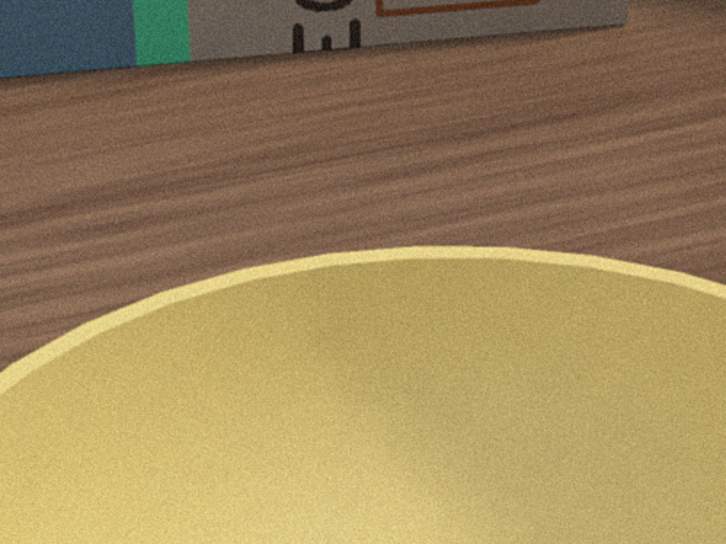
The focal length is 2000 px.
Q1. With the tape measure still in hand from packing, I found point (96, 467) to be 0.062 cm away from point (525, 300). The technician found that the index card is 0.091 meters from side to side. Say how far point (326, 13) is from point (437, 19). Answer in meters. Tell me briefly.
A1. Around 0.024 meters, point to point.

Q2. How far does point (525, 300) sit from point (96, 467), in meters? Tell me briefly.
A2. That 0.062 cm doesn't fit this picture. I'd estimate 0.062 meters.

